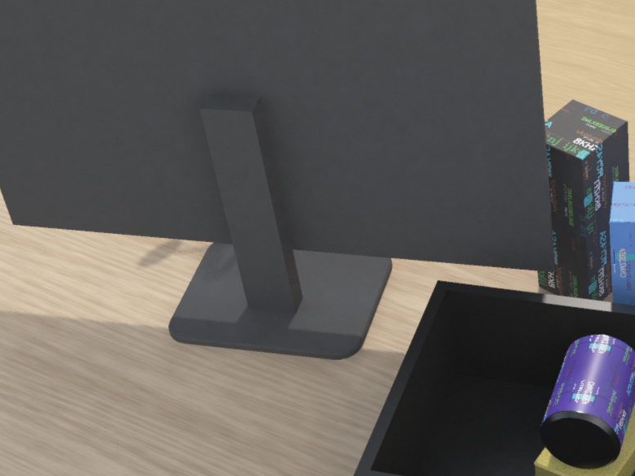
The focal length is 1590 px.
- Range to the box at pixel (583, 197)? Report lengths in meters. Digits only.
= 1.57
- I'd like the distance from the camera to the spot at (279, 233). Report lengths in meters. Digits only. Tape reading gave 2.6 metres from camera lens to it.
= 2.6
